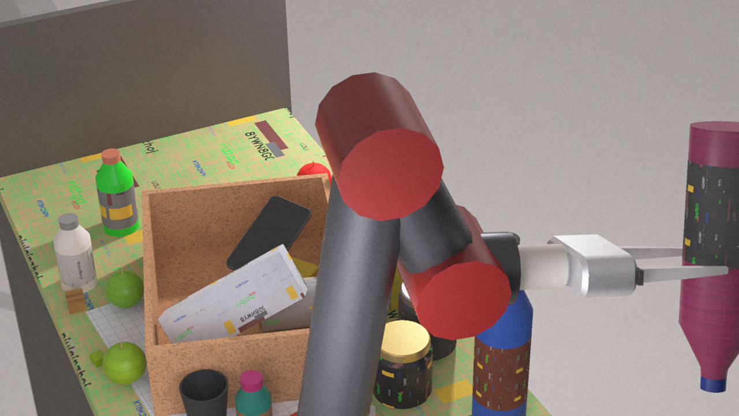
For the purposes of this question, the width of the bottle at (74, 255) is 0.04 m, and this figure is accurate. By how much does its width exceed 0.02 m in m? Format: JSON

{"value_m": 0.02}

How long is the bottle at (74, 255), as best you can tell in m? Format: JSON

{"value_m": 0.09}

